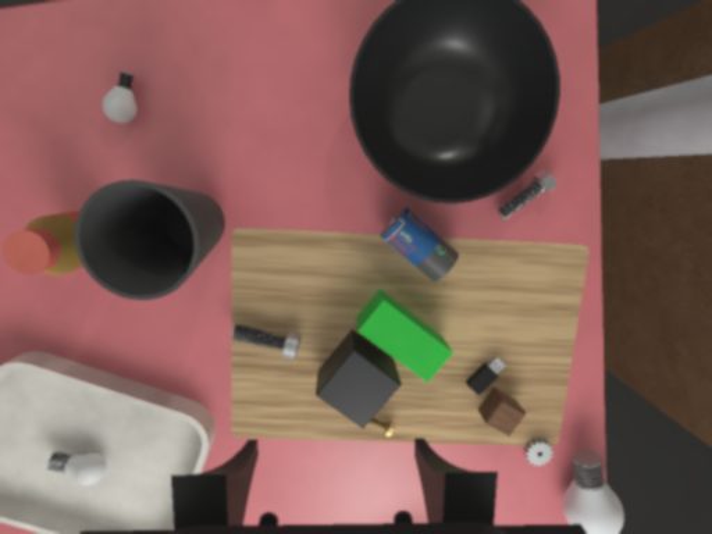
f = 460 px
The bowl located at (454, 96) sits 38 cm from the camera.
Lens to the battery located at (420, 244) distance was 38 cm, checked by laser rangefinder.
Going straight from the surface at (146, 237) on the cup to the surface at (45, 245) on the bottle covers 7 cm.
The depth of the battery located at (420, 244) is 38 cm.
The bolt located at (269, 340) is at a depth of 41 cm.
